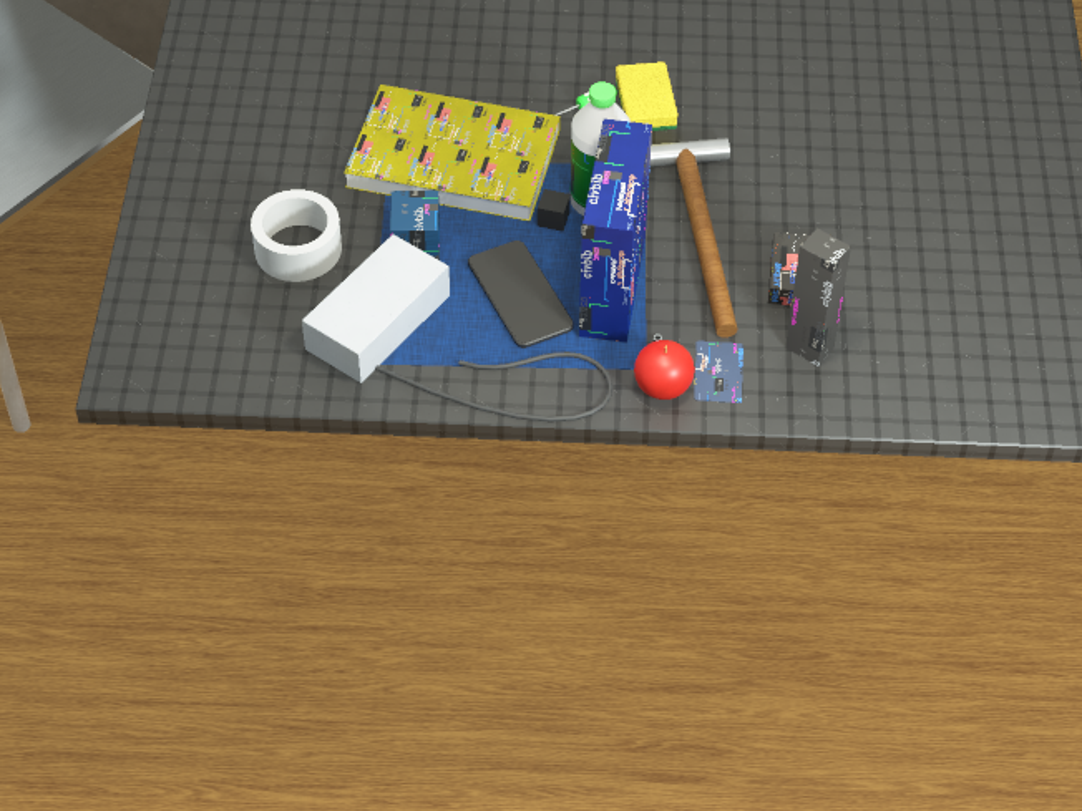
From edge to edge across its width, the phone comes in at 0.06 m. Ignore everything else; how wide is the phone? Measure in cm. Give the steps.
Actual span: about 6.0 cm (given)
So the width is 6.0 cm.
